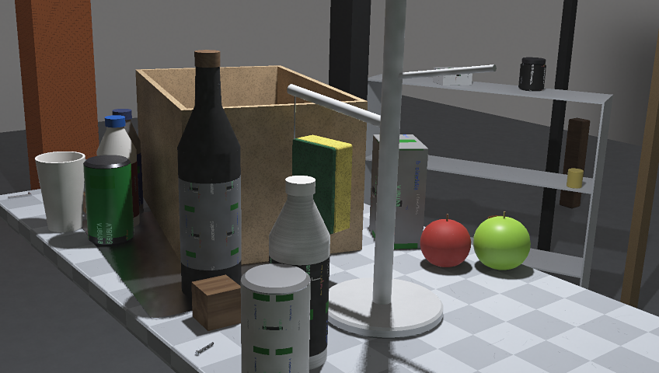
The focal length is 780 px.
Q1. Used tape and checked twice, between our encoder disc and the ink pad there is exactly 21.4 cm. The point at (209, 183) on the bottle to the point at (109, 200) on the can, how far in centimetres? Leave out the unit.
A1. 25.7

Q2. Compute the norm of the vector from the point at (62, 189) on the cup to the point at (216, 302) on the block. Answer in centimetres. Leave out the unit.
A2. 40.5

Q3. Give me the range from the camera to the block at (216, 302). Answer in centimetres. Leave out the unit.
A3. 88.2

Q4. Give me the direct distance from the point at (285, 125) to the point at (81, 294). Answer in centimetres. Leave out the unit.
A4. 205.7

